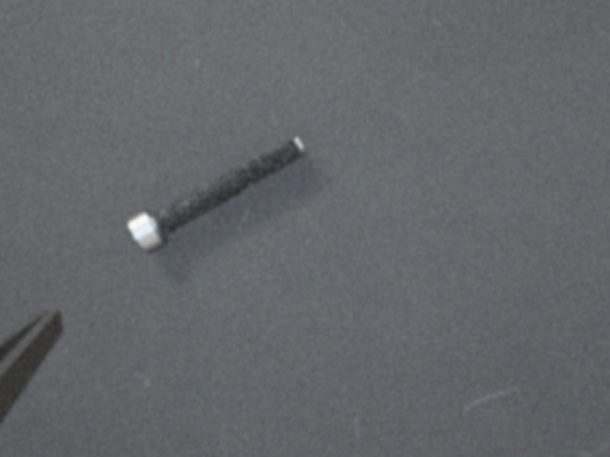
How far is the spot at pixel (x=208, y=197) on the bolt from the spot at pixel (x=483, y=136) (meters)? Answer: About 0.08m
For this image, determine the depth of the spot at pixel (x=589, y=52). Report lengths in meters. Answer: About 0.22m
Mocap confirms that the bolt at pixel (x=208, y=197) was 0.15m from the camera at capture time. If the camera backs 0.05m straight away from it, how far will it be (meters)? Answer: 0.2m
